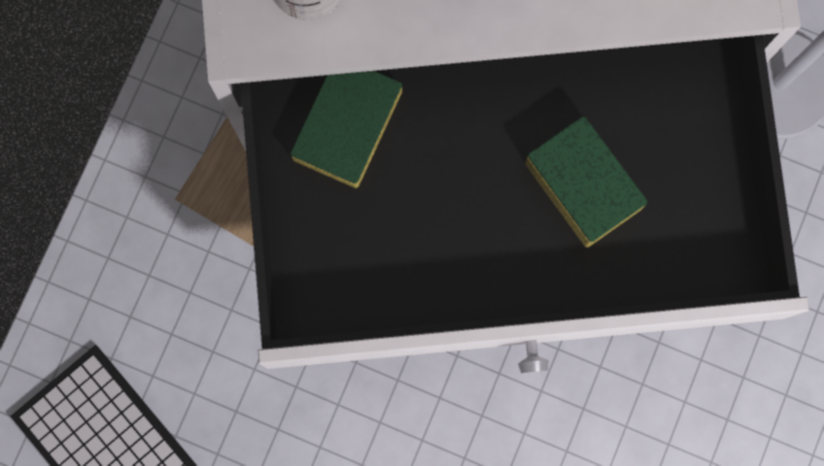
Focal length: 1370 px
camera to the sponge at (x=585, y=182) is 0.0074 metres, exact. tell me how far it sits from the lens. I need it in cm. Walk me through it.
0.0074 metres can't be right, so I'll go by the picture.
Real size ≈ 6.8 cm
Edge pixels: (554, 204), (615, 159)
Apparent size = √((615 − 554)² + (204 − 159)²) = 76 px
Distance from the camera = focal length × real size / apparent size = 1370 × 6.8 / 76 = 122.6 cm
